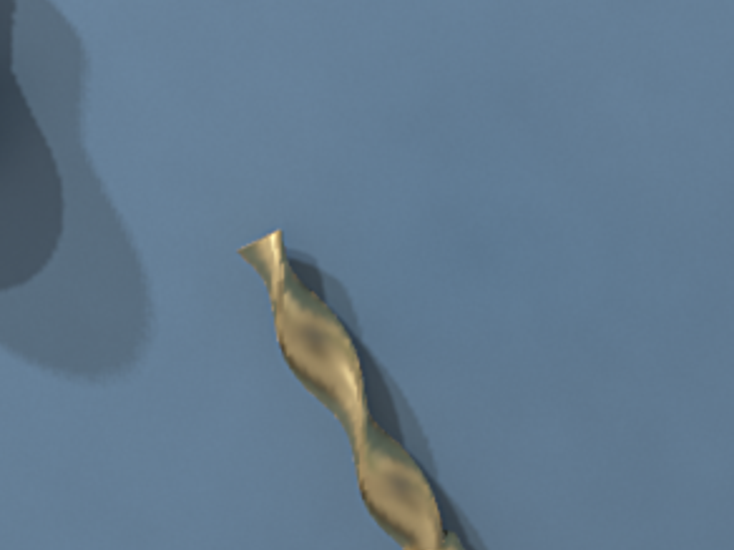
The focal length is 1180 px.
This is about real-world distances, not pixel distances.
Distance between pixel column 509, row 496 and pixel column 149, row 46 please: 108 millimetres
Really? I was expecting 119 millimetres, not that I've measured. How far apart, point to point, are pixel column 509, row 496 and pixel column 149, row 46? 108 millimetres
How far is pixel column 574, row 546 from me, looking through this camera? 227 millimetres
